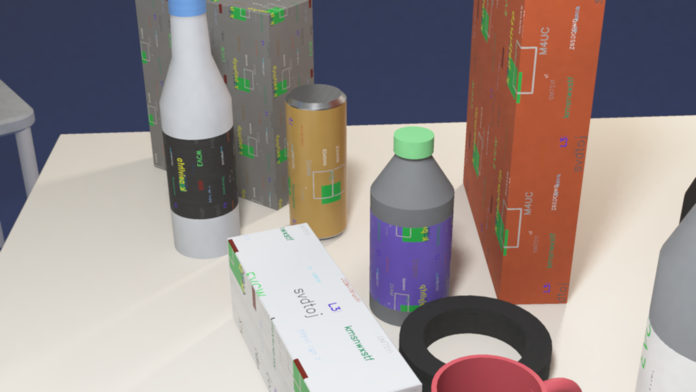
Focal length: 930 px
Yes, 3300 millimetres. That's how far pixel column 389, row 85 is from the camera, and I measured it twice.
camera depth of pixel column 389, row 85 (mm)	3300
